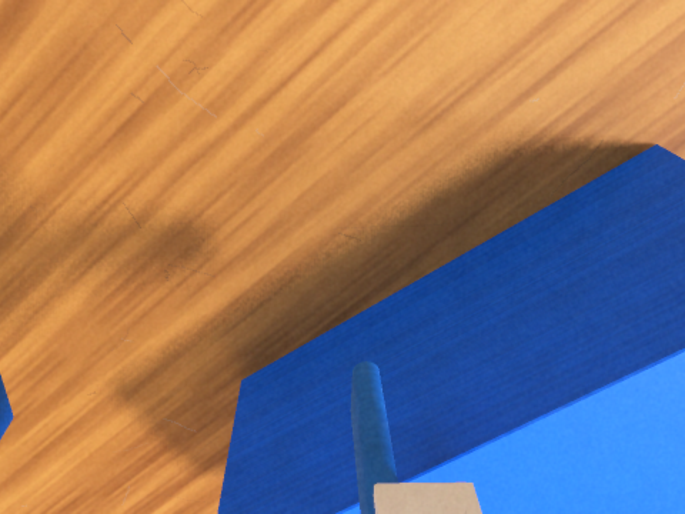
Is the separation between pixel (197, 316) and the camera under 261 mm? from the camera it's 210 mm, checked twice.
Yes

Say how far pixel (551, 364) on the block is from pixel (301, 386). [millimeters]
Straight line: 84 mm.

